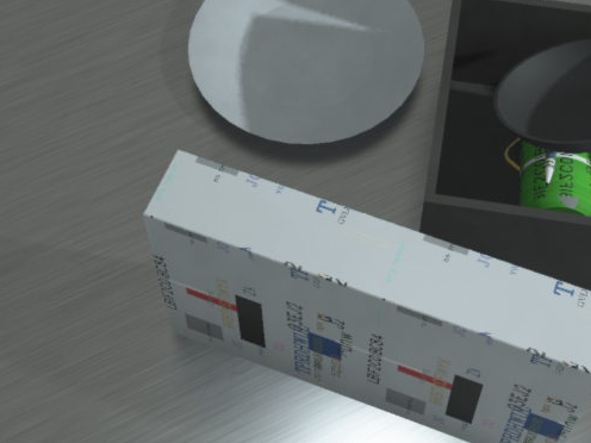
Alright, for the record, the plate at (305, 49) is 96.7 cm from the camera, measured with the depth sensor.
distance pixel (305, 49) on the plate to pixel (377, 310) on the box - 33 cm
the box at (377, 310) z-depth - 69.7 cm
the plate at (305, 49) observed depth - 96.7 cm
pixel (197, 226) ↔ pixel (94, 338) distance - 18.8 cm
